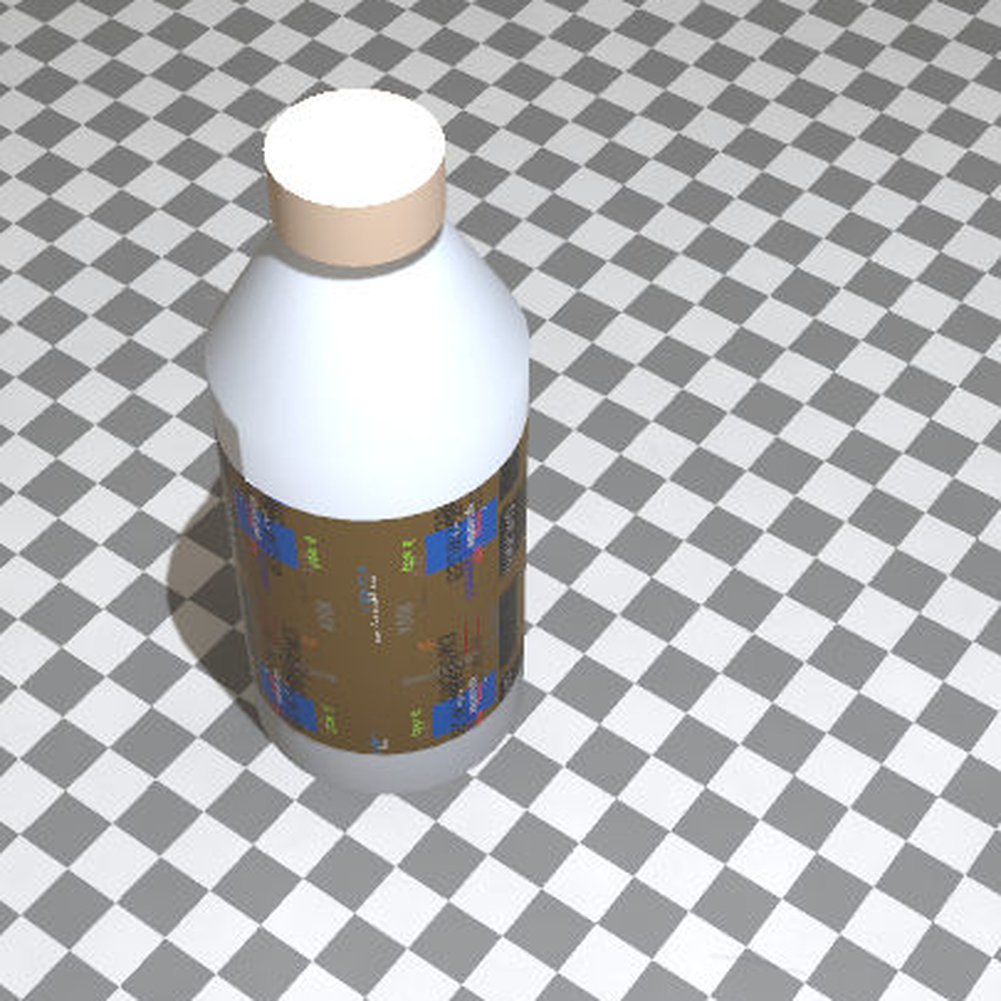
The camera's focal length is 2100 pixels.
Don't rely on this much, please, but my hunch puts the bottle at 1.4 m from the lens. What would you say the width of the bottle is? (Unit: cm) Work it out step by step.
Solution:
Depth ≈ 38.5 cm
Edge pixels: (216, 441), (527, 441)
Apparent size = 527 − 216 = 311 px
True size = depth × apparent size / focal length = 38.5 × 311 / 2100 = 5.7 cm
